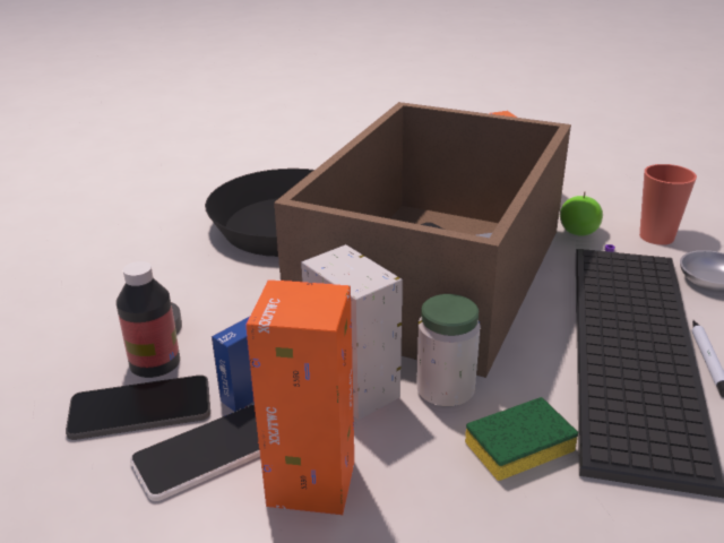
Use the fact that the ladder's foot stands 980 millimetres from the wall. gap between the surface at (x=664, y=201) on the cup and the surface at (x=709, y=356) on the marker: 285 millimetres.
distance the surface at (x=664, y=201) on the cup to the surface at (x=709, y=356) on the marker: 285 millimetres.
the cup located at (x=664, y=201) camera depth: 1067 millimetres.
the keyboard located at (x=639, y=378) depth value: 828 millimetres.
